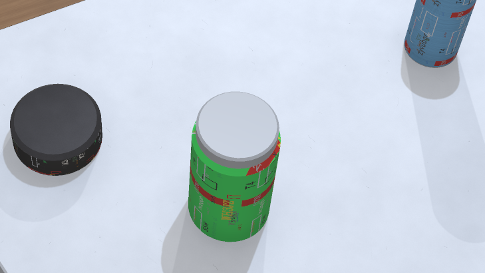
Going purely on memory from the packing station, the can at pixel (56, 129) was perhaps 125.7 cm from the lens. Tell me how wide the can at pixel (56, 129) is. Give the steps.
Distance from the camera ≈ 101.5 cm
Edges: (10, 129), (101, 129)
Apparent span = 101 - 10 = 91 px
Focal length ≈ 1100 px
True span = distance from the camera · apparent span / focal length = 101.5 · 91 / 1100 = 8.4 cm
